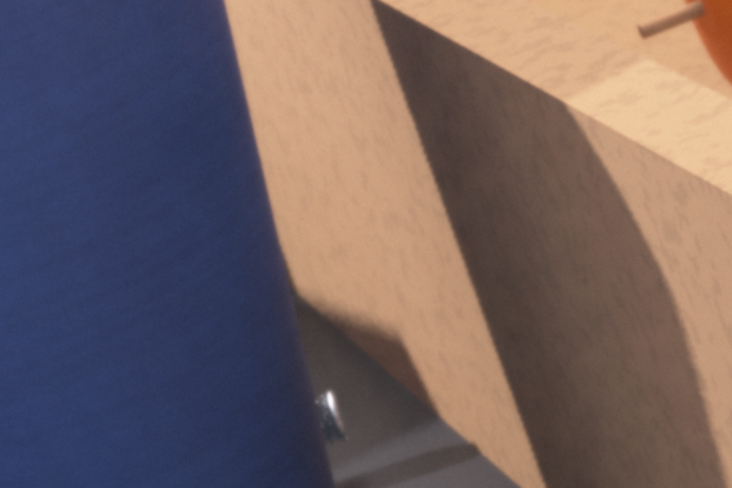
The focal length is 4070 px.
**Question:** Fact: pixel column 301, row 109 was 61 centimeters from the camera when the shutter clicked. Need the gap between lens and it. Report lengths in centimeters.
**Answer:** 61 centimeters

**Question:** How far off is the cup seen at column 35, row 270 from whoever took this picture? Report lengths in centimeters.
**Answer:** Approx. 48.6 centimeters

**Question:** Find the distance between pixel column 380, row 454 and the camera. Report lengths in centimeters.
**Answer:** Approx. 59.2 centimeters

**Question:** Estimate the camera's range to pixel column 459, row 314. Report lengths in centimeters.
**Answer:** Approx. 55.7 centimeters

